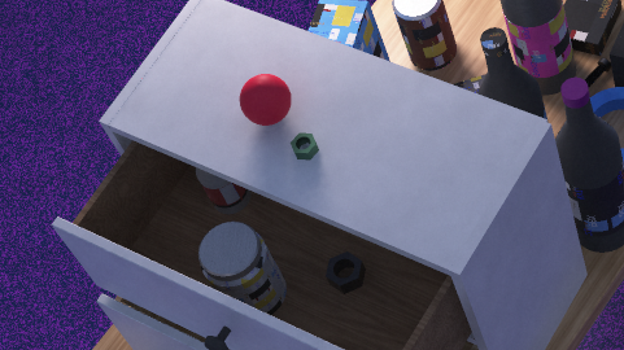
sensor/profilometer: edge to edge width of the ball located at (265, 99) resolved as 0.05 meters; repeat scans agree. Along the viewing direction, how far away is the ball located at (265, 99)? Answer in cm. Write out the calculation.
Actual size ≈ 5.0 cm (given)
Endpoints: (240, 99), (291, 99)
Size in pixels = 291 - 240 = 51 px
Focal length ≈ 1660 px
Depth = focal length * actual size / size in pixels = 1660 * 5.0 / 51 = 162.7 cm
